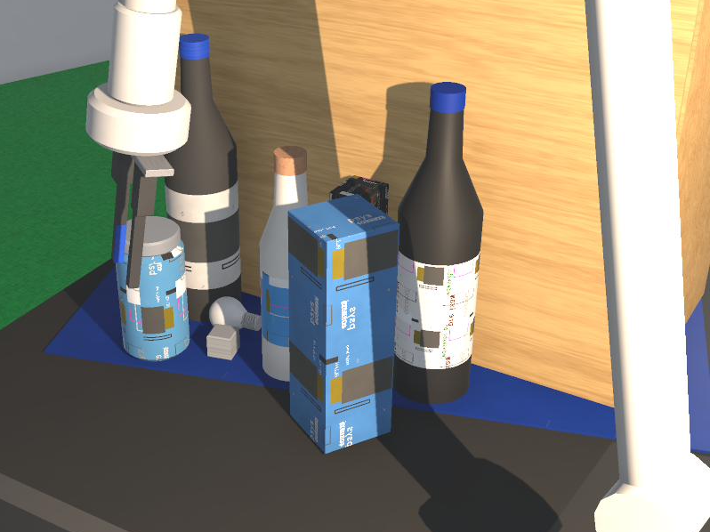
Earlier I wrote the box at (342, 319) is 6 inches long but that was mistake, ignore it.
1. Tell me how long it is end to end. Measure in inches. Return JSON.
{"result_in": 9}
